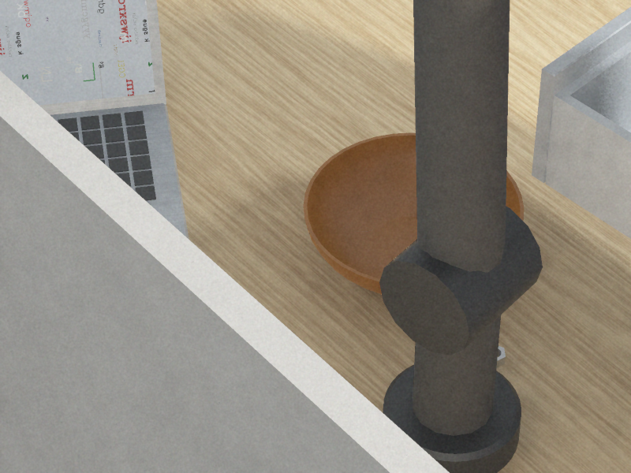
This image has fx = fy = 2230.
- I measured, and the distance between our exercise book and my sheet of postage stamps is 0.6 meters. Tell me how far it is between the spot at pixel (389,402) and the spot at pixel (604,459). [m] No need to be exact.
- Just about 0.17 meters.
